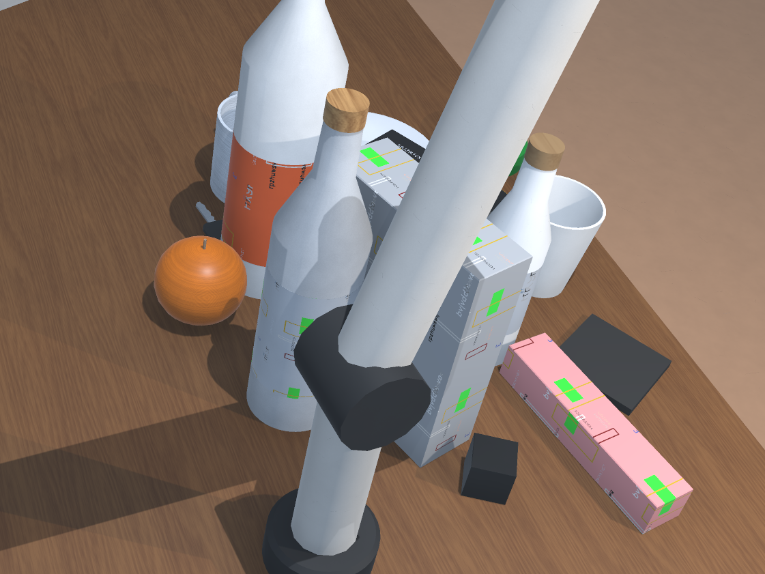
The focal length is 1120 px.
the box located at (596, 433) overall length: 21 cm
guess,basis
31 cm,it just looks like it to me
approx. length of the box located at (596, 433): 21 cm
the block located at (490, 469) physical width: 4 cm
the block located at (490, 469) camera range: 90 cm
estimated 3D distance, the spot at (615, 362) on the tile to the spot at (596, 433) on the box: 13 cm
